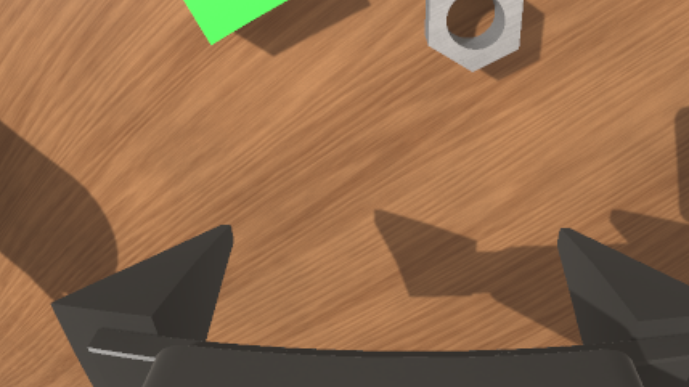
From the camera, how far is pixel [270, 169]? 17.1 centimeters.
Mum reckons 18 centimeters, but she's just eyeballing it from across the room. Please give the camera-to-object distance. 17.1 centimeters.
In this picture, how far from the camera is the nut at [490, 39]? 13.3 centimeters.
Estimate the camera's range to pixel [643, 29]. 13.4 centimeters.
